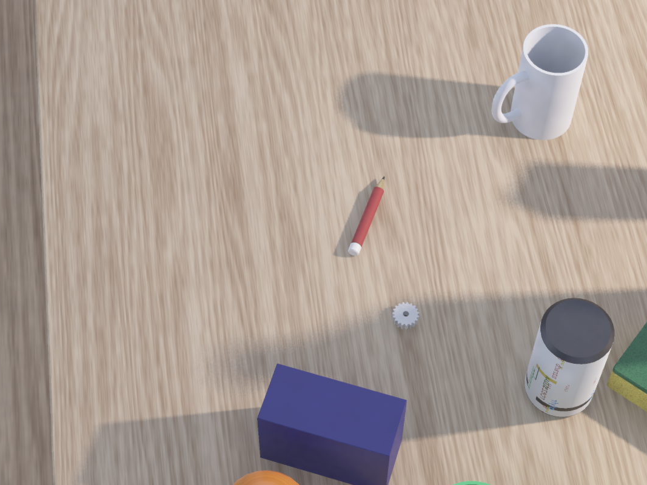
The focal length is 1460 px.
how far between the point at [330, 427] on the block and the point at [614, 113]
0.52 meters
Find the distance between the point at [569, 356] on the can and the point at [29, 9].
1.54 meters
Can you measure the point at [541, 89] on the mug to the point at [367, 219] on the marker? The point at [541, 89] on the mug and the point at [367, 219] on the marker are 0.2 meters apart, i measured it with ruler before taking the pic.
0.2 meters
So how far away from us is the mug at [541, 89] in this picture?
1.35 meters
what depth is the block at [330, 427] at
1.17 meters
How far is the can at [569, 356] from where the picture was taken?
1.17 meters
